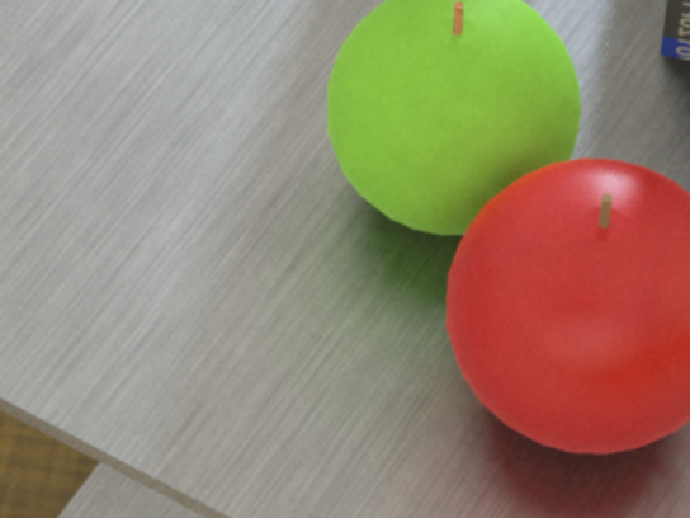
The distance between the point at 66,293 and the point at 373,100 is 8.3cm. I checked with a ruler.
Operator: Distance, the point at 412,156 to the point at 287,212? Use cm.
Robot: 4.9
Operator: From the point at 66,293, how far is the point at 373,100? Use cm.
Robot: 8.3
